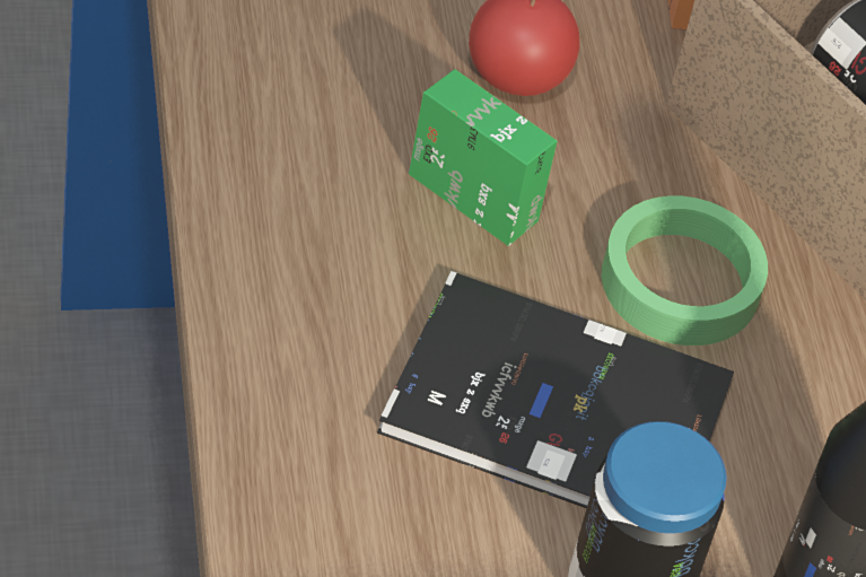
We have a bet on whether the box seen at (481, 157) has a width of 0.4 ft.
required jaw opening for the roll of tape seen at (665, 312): 0.3 ft
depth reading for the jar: 4.4 ft
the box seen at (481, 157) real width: 0.3 ft
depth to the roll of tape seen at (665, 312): 5 ft
